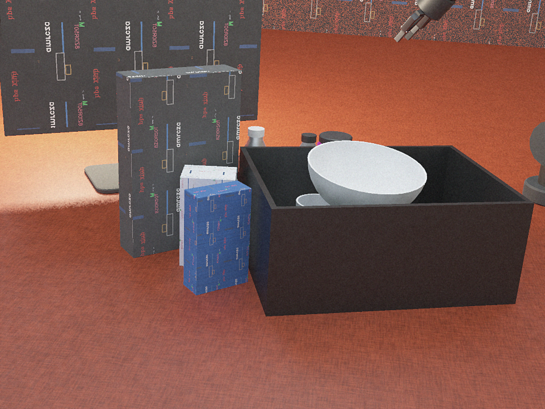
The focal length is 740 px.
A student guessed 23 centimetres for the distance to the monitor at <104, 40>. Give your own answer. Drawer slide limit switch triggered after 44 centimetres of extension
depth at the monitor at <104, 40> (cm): 150
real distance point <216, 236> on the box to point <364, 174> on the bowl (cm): 32
